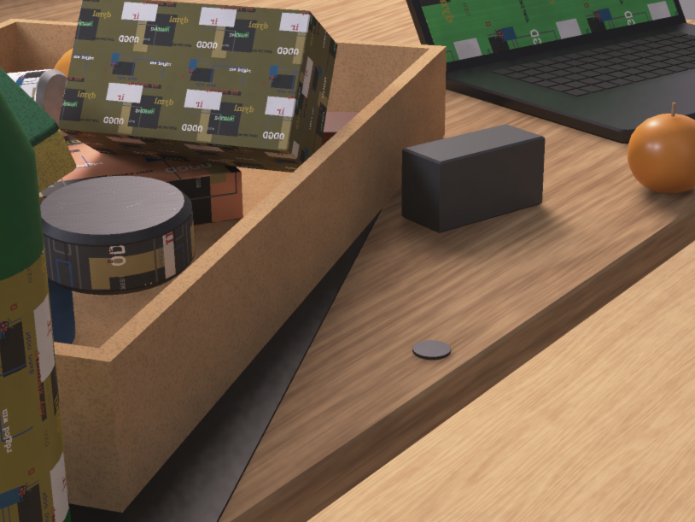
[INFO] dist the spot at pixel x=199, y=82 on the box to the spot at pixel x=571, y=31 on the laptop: 602 millimeters
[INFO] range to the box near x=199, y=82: 899 millimeters
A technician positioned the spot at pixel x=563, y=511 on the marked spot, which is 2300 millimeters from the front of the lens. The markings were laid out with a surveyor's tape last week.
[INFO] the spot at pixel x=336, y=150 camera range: 862 millimeters
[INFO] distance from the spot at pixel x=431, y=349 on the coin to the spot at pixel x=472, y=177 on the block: 206 millimeters
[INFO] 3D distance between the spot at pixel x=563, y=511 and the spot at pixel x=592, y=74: 1190 millimeters
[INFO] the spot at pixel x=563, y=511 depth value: 2300 millimeters
